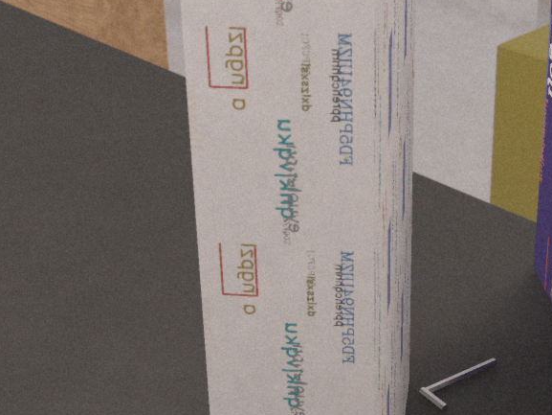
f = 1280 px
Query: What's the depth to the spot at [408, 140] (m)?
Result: 0.55
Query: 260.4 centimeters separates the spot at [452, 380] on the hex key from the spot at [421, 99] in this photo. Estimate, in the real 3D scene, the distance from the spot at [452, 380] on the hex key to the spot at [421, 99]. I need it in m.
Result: 2.604
